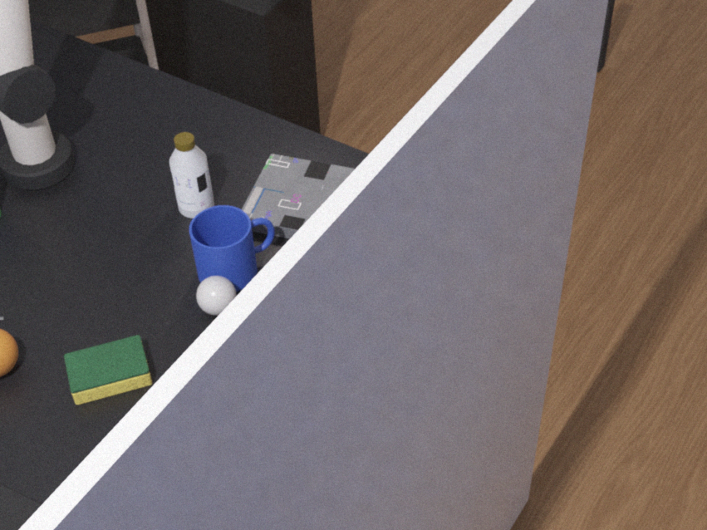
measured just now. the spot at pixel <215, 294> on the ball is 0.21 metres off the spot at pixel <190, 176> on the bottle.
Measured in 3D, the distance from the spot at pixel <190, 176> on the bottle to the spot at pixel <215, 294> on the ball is 0.21 metres.
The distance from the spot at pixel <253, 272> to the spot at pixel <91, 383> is 0.29 metres.
